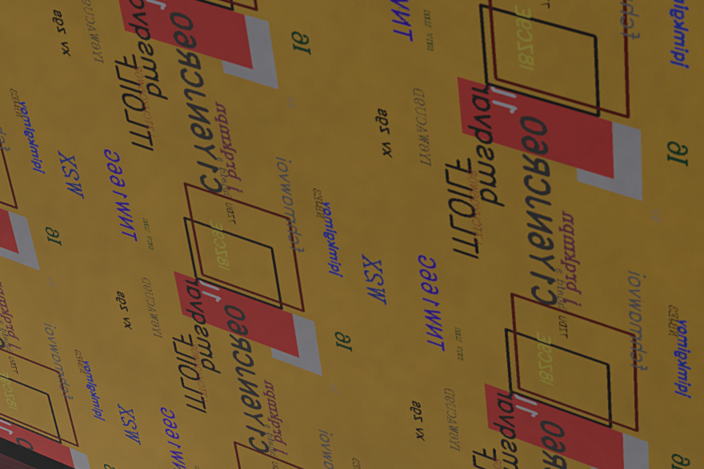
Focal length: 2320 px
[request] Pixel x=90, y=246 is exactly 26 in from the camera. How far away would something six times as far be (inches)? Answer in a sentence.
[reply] Going by the figure you gave, it's 156 in.
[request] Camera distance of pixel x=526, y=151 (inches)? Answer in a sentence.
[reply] The distance between the lens and pixel x=526, y=151 is 21.2 in.
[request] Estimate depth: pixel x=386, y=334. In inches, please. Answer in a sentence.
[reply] Relative to the camera, pixel x=386, y=334 sits at a depth of 24 in.
